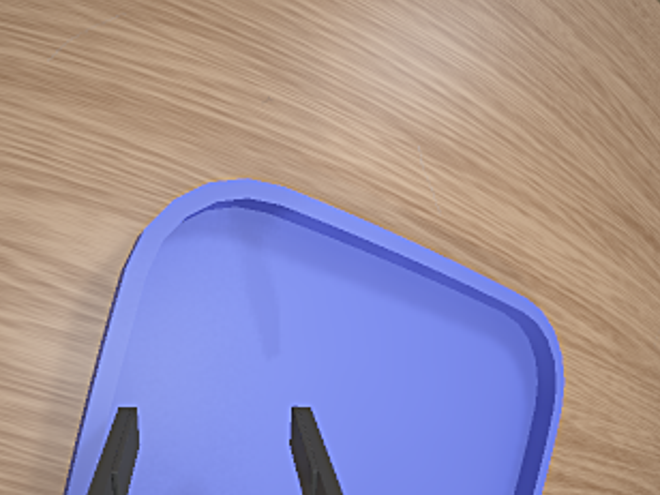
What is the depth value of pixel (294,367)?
178 millimeters
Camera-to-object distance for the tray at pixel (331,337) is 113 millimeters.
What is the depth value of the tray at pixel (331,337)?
113 millimeters
